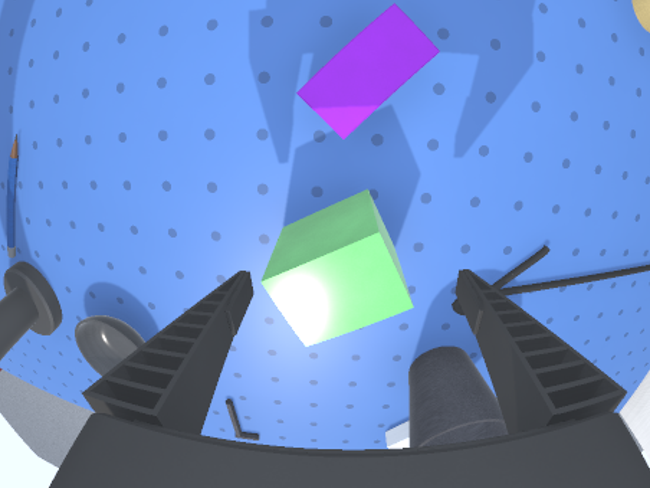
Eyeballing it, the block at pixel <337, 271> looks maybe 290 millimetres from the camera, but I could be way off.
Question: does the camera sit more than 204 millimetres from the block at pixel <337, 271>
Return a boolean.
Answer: False

